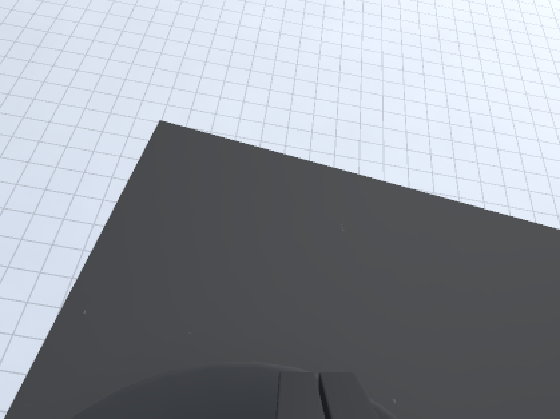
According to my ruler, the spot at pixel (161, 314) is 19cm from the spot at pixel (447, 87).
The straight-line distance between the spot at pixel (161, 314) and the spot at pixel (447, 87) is 19cm.
